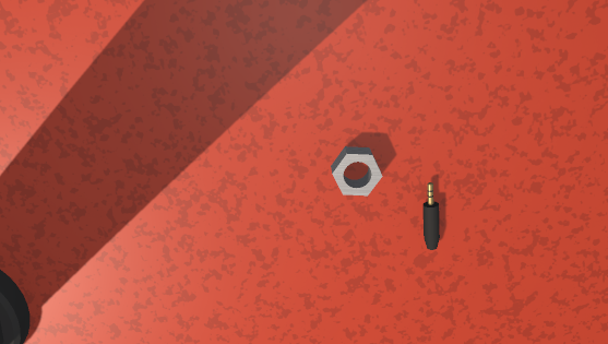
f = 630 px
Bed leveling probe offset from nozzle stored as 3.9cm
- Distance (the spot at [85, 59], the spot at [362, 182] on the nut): 17.5cm
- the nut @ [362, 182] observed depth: 37.7cm
